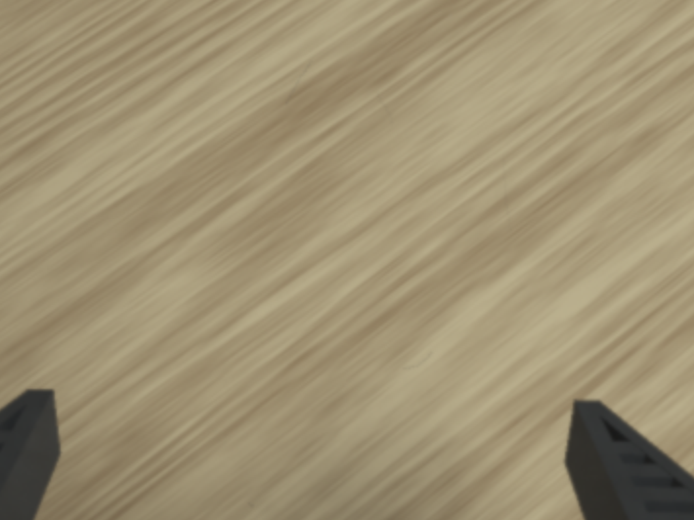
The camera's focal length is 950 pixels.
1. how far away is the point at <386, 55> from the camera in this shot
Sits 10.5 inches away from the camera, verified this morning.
The answer is 10.5 inches.
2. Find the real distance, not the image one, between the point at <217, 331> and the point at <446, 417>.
2.4 inches
